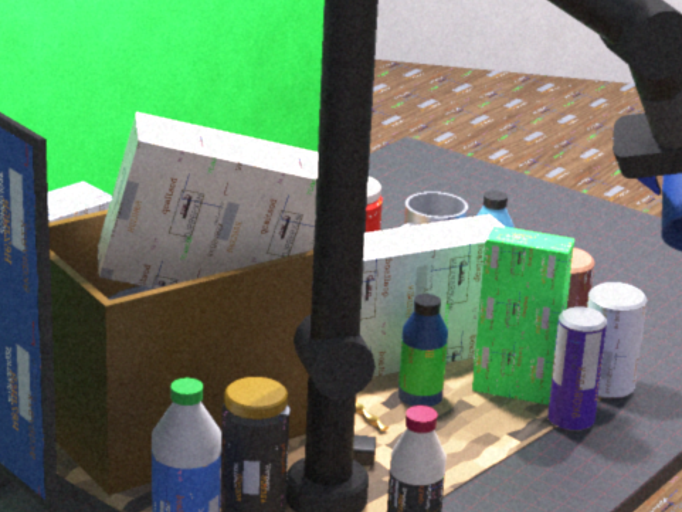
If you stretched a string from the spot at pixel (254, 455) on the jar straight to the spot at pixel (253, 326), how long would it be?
Around 17 cm.
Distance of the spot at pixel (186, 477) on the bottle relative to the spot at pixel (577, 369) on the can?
Looks like 49 cm.
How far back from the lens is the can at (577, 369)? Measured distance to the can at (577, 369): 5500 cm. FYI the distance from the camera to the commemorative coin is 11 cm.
5500 cm can't be right. It looks like about 199 cm.
